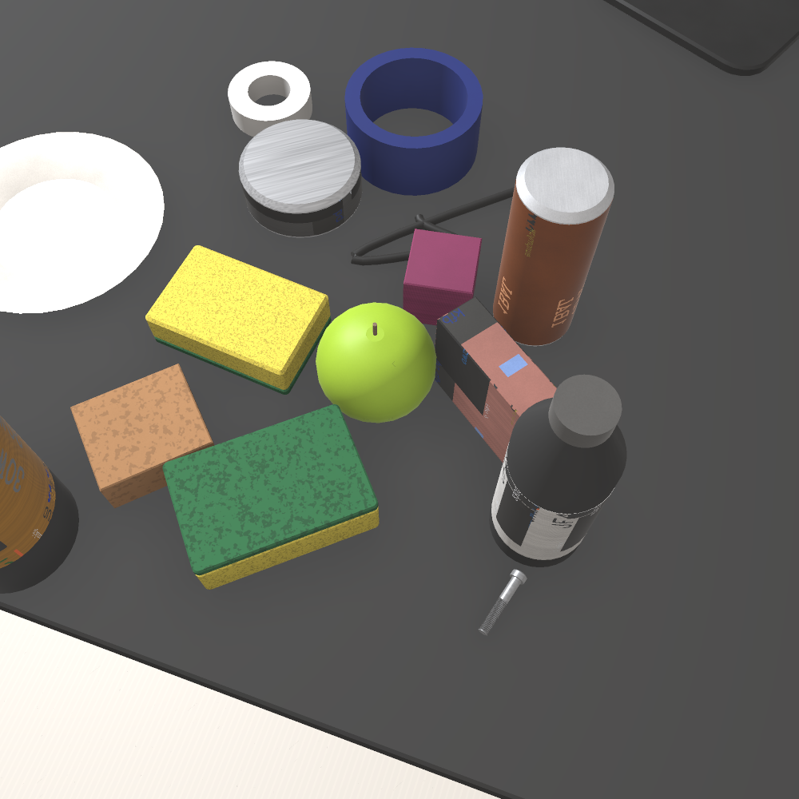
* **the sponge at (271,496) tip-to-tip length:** 11 cm
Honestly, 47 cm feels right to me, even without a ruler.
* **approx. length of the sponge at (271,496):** 11 cm
